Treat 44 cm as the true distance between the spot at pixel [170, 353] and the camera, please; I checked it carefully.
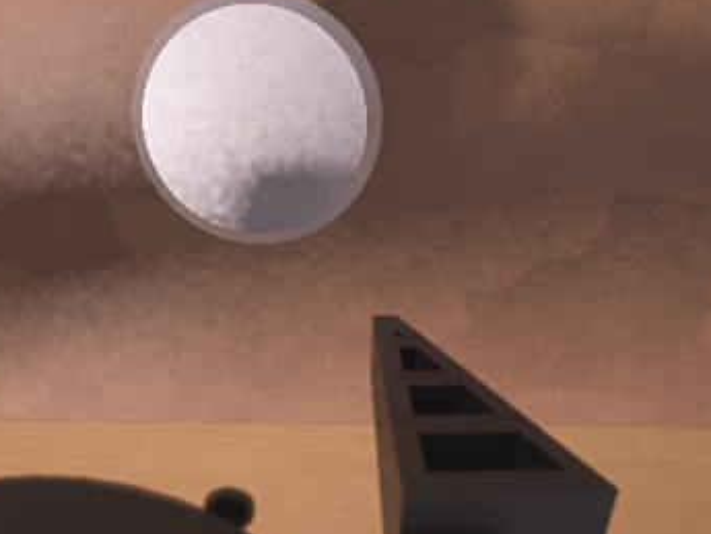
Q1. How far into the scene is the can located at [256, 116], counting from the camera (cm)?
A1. 24.1 centimetres.

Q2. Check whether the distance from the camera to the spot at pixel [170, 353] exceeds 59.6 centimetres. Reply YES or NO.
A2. NO.

